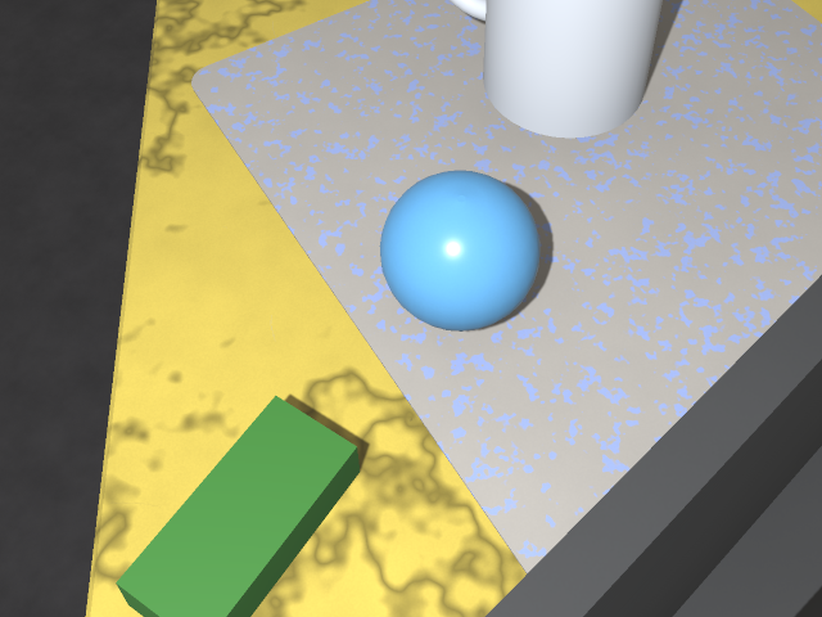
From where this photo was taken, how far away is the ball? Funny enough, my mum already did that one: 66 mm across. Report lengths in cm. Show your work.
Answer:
True size = 6.6 cm (your figure)
Edges: (388, 214), (531, 286)
Size in the image = √((531 − 388)² + (286 − 214)²) = 160 px
Focal length ≈ 1090 px
Distance = focal length × true size / size in the image = 1090 × 6.6 / 160 = 45.0 cm
